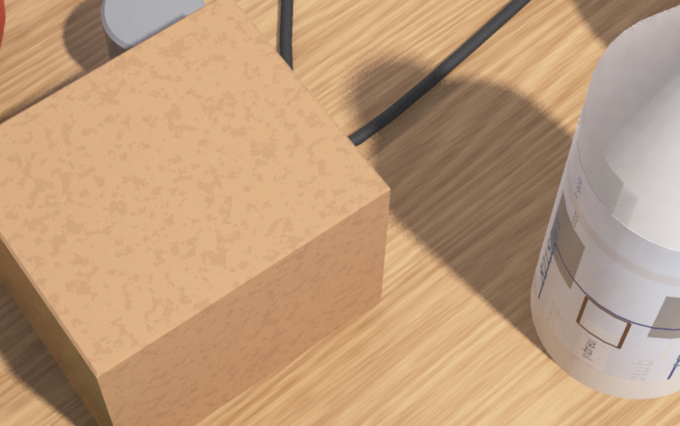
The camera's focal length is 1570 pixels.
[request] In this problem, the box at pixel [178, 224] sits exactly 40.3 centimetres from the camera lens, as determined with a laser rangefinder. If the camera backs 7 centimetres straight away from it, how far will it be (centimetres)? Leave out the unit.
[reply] 47.3
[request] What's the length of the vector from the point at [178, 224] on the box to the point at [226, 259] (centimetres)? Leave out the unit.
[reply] 1.6
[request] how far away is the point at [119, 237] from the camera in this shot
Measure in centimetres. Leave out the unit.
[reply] 40.1
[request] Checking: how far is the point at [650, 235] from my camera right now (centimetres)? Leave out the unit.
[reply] 37.3
